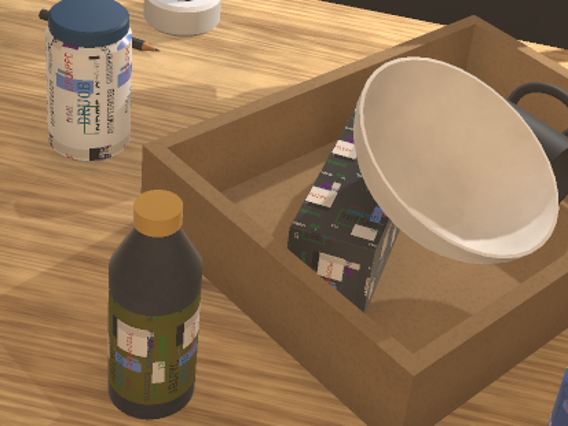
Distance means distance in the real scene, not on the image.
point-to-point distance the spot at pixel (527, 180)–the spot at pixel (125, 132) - 35 cm.
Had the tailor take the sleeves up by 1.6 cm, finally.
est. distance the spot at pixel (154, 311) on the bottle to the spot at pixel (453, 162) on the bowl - 31.4 cm.
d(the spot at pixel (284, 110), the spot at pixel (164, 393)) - 29.7 cm.
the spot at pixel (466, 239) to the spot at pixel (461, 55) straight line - 29.8 cm.
